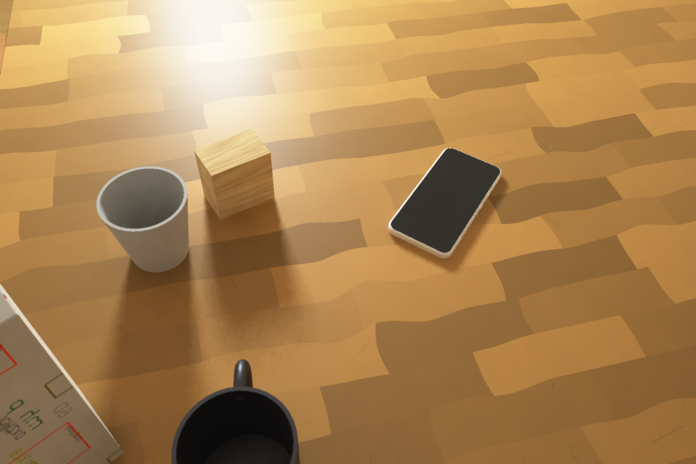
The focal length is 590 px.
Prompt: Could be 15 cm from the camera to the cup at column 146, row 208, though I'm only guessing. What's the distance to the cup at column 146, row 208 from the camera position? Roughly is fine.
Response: ~58 cm

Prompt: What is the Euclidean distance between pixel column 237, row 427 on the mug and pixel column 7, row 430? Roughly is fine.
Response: ~16 cm

